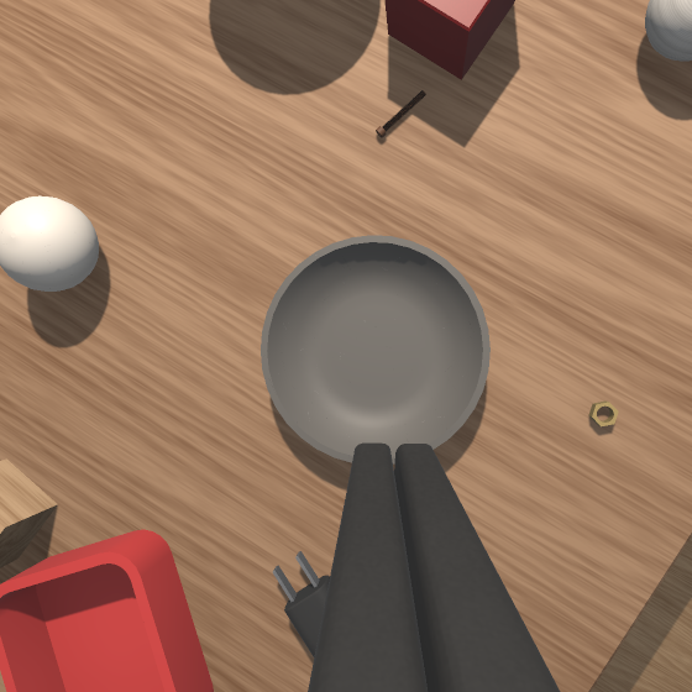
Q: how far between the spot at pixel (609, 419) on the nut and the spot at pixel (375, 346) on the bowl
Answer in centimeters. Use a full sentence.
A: Measured point to point, the spot at pixel (609, 419) on the nut and the spot at pixel (375, 346) on the bowl are 10.6 cm apart.
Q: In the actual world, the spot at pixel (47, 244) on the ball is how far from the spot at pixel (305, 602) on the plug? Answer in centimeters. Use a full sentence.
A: The distance from the spot at pixel (47, 244) on the ball to the spot at pixel (305, 602) on the plug is 18.9 cm.
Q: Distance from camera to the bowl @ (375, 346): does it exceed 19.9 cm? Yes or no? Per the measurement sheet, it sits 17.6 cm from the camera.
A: No
